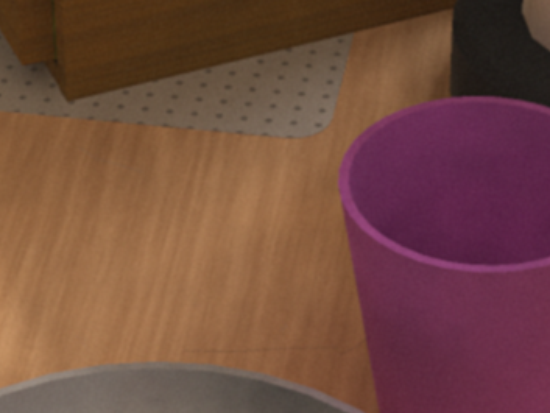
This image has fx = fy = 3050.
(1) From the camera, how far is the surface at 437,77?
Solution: Around 107.6 cm
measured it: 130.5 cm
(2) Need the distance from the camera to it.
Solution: 130.5 cm
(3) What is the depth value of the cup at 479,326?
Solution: Around 105.7 cm
